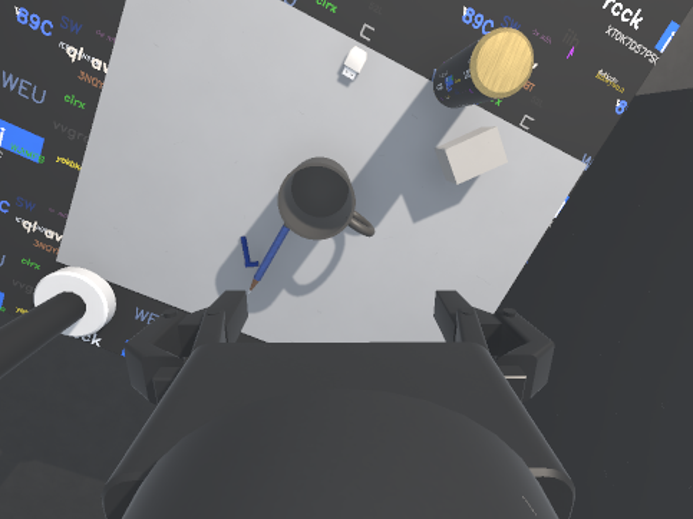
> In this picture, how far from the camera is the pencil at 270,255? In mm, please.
approximately 488 mm
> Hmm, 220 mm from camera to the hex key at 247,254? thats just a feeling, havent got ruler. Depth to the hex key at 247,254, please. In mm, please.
approximately 490 mm
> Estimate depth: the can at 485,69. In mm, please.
approximately 316 mm
